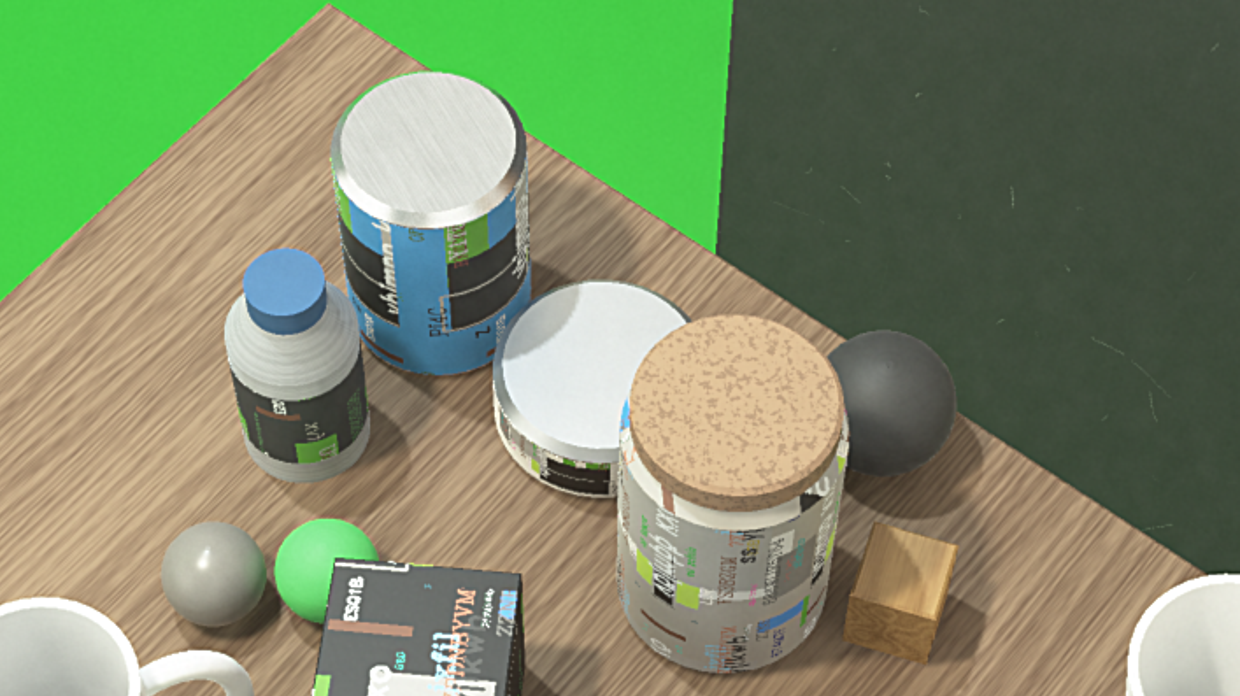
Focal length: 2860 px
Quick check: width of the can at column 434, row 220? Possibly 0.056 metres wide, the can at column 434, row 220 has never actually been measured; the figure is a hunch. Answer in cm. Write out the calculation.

Distance: about 108.7 cm
Edges: (339, 226), (528, 220)
Apparent size = sqrt((528 - 339)^2 + (226 - 220)^2) = 189 px
Physical size = distance * apparent size / focal length = 108.7 * 189 / 2860 = 7.2 cm
